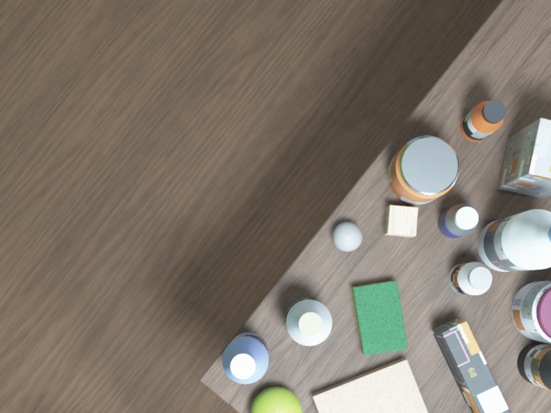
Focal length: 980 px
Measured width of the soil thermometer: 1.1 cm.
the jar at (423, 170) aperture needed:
8.4 cm
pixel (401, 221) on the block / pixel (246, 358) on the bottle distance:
33.7 cm
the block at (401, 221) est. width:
4.3 cm
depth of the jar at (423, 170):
130.5 cm
